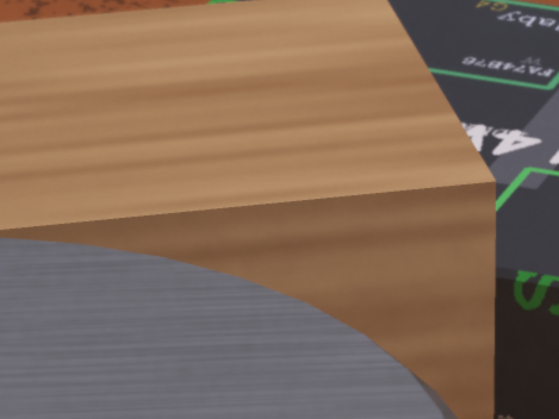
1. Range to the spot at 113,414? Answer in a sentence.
It's roughly 29.5 cm from the lens.
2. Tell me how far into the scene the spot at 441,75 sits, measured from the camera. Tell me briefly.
Looks like 52 cm.
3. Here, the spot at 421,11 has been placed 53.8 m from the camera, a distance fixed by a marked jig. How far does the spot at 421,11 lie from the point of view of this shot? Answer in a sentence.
That 53.8 m doesn't fit this picture. I'd estimate 53.8 cm.
